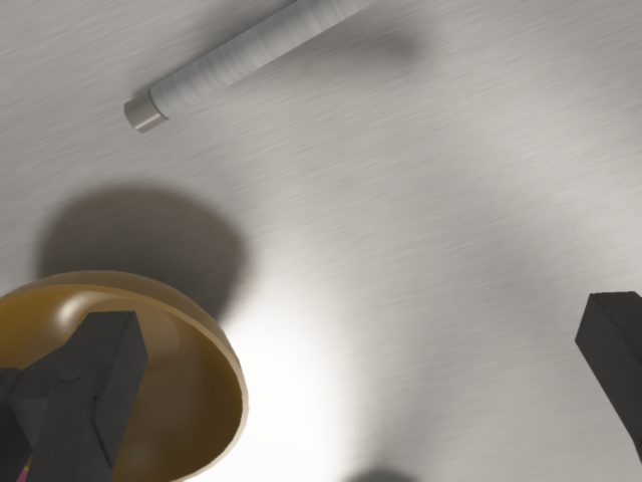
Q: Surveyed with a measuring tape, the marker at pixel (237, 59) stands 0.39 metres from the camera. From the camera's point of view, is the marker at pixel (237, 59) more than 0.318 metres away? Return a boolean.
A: true
